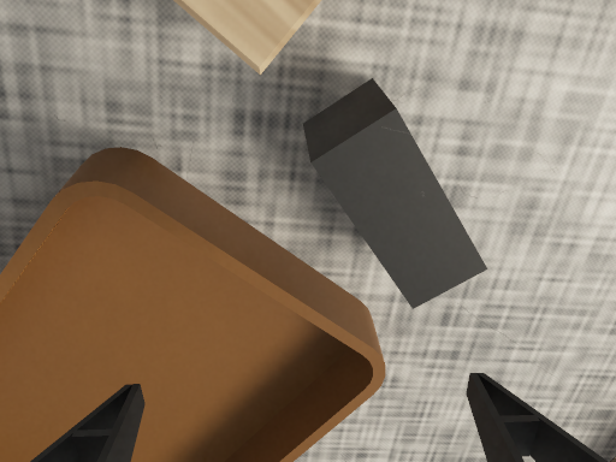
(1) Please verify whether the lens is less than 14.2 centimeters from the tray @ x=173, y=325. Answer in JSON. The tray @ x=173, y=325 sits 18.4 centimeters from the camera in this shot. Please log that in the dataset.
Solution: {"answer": false}
